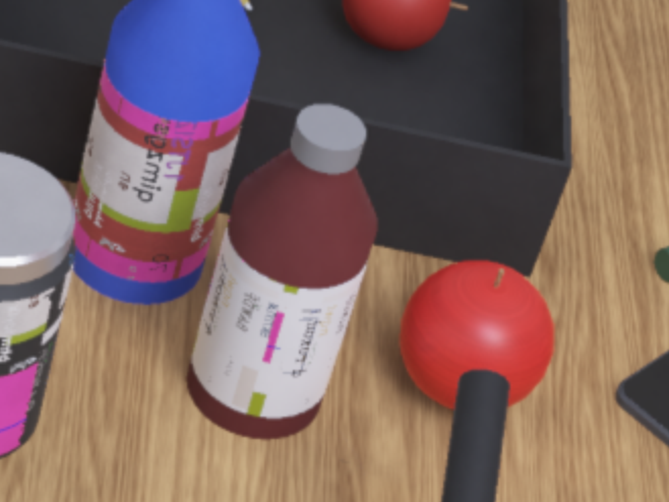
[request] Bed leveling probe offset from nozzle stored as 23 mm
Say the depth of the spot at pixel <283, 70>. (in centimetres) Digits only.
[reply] 135.3
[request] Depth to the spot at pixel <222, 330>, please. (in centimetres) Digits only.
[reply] 112.4
